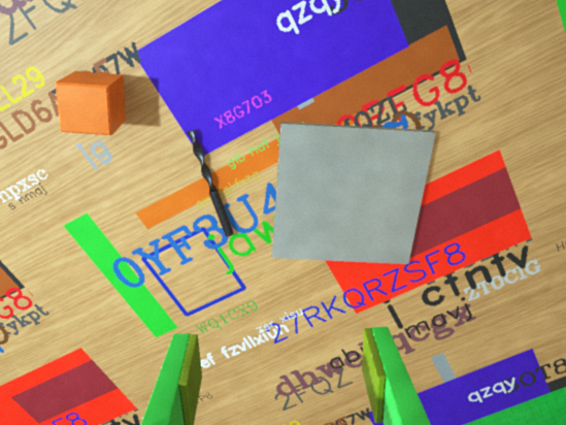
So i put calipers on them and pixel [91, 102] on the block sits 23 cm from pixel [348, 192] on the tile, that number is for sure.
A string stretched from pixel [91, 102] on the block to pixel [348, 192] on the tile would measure 23 cm.
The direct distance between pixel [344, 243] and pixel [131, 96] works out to 23 cm.
